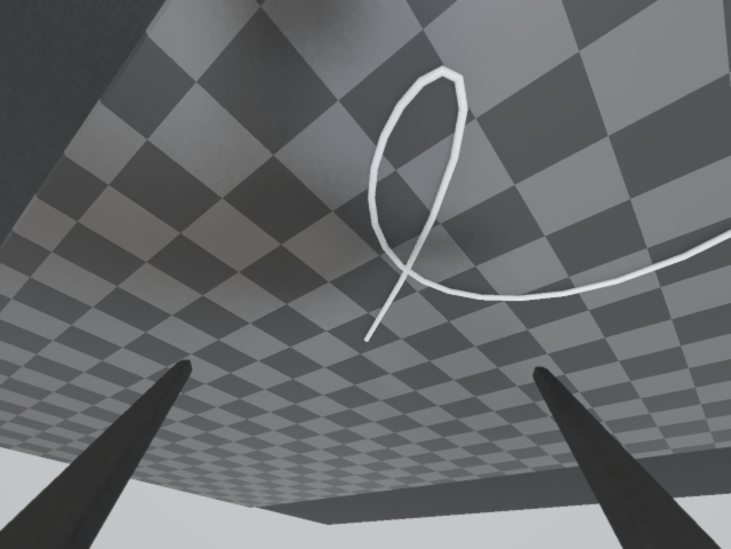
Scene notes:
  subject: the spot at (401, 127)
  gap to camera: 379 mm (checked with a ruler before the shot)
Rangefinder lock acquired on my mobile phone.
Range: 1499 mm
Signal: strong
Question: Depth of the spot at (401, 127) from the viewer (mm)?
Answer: Depth: 379 mm.

